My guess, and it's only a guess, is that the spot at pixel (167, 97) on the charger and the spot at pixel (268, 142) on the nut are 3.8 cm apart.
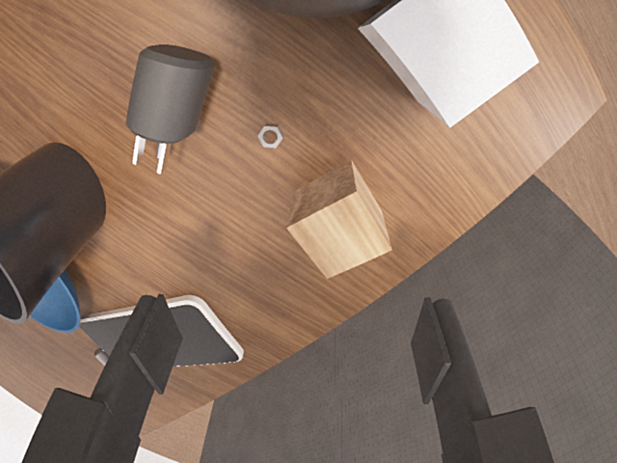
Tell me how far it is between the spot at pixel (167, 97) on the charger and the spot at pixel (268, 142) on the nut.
~5.1 cm
